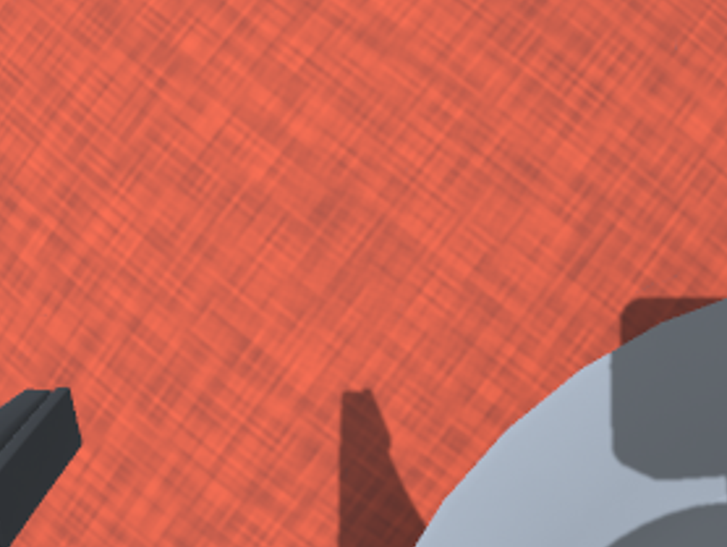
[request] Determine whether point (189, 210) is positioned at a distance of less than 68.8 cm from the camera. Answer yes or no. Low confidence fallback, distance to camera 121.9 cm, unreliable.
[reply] yes
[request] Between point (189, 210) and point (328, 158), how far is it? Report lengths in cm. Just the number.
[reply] 4.1
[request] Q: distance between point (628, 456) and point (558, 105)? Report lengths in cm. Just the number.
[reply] 9.6
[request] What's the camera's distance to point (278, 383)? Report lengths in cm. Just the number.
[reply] 22
